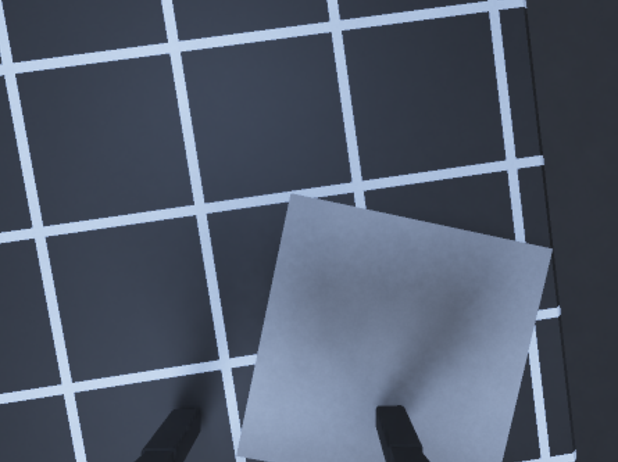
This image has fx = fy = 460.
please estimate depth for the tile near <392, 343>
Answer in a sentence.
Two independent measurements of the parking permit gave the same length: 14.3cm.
The depth of the tile near <392, 343> is 14cm.
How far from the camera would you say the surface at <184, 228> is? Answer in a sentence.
The depth of the surface at <184, 228> is 14cm.
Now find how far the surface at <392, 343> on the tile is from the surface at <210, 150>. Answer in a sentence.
From the surface at <392, 343> on the tile to the surface at <210, 150> it is 8cm.
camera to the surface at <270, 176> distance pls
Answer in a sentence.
Seen from the camera, the surface at <270, 176> lies at a depth of 13.9cm.
